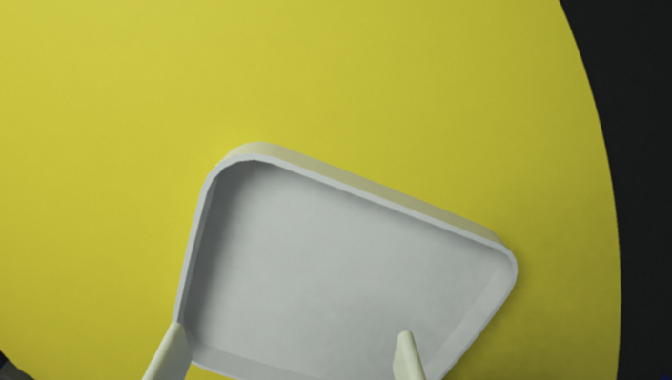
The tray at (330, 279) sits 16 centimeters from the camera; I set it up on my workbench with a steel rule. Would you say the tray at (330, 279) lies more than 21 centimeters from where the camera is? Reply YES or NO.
NO
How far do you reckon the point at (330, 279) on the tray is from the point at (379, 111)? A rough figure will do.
about 8 centimeters
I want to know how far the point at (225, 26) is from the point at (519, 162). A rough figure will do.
about 14 centimeters
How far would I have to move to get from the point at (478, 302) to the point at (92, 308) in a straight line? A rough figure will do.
about 22 centimeters
